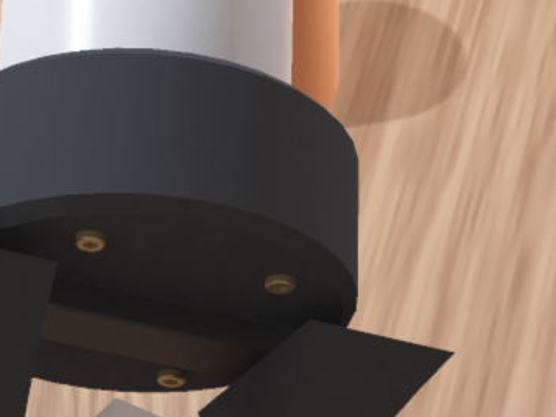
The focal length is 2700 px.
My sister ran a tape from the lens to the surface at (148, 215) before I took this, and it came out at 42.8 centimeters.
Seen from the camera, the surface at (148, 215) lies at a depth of 42.8 centimeters.
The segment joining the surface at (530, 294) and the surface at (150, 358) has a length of 56.7 centimeters.
